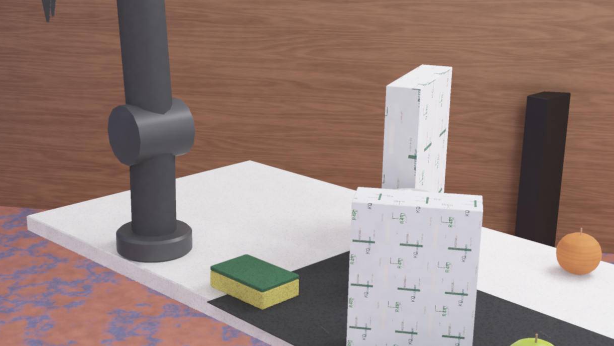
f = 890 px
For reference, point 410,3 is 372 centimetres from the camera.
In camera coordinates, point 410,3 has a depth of 372 centimetres.
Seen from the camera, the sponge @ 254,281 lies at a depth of 123 centimetres.
